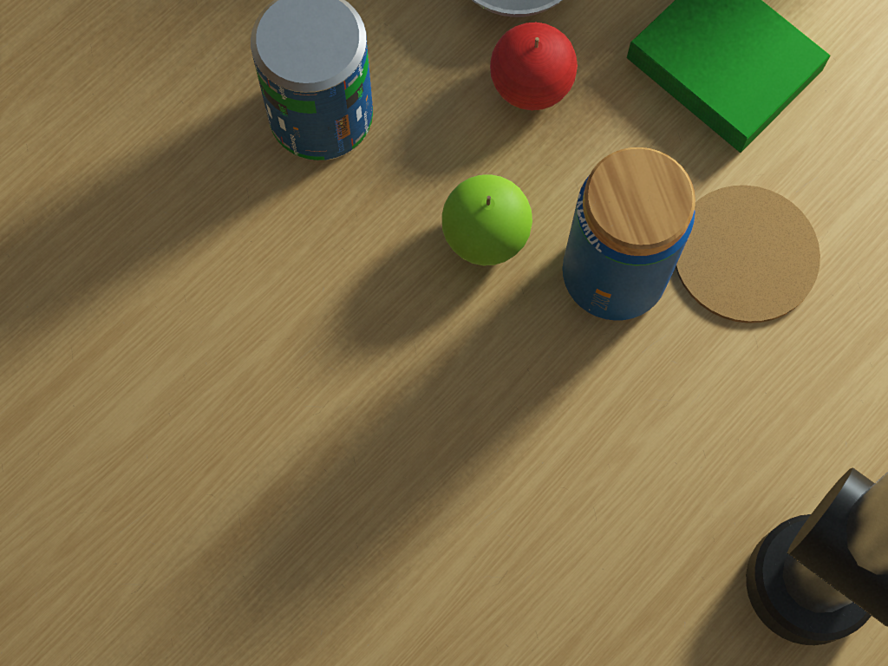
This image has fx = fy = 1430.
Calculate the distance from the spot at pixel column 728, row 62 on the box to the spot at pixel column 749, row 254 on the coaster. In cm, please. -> 13.8
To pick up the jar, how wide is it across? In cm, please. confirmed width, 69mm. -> 6.9
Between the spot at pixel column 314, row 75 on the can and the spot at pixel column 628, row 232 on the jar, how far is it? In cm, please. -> 22.2
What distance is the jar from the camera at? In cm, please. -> 84
